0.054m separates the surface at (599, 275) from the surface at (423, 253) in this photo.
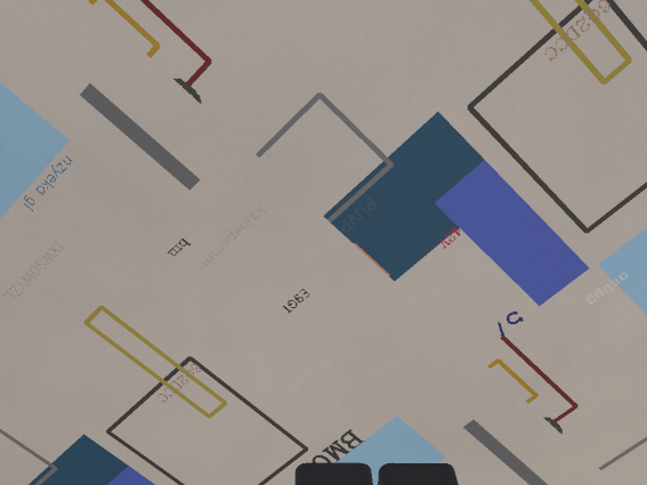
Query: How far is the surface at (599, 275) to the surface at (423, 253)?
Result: 0.054m
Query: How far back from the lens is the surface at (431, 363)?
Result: 0.245m
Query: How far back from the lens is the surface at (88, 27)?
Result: 0.199m
